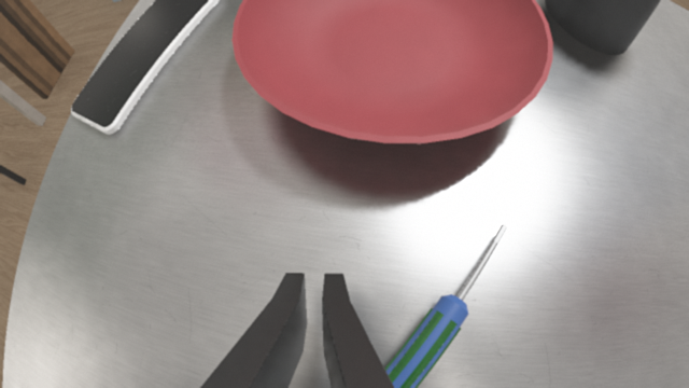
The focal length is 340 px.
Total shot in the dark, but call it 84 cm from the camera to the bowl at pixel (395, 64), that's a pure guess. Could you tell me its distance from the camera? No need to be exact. 19 cm.
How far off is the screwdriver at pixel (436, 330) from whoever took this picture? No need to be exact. 13 cm.
